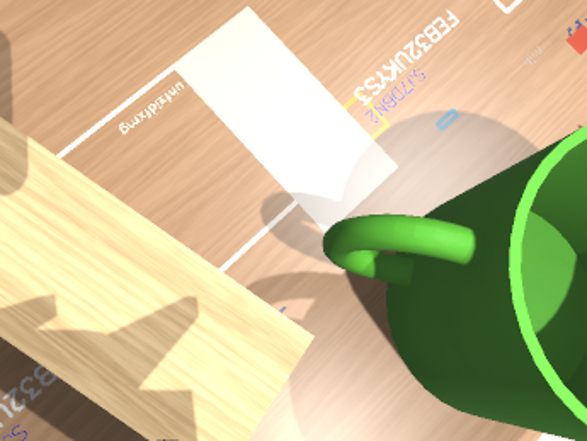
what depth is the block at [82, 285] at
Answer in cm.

22

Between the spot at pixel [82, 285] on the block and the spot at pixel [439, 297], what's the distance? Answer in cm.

10.8

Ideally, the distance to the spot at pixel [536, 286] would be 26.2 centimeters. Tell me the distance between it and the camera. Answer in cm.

28.5

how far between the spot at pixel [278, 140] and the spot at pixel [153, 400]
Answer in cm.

11.3

